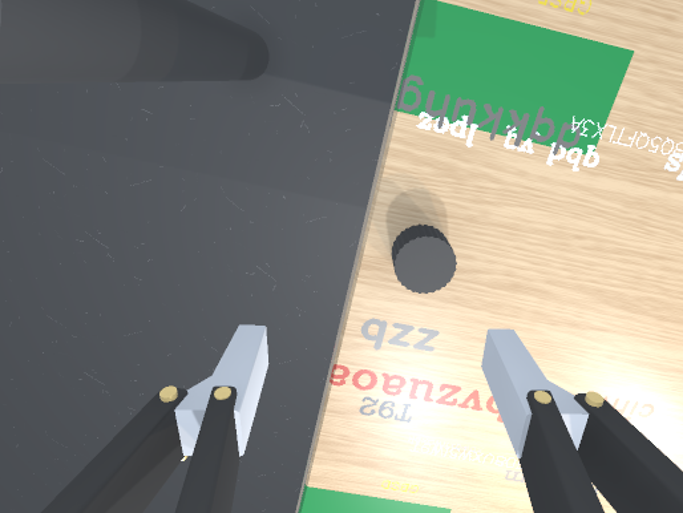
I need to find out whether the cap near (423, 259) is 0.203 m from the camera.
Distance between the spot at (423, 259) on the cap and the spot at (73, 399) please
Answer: 1.189 m
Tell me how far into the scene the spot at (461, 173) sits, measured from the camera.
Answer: 0.247 m
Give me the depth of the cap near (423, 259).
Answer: 0.245 m
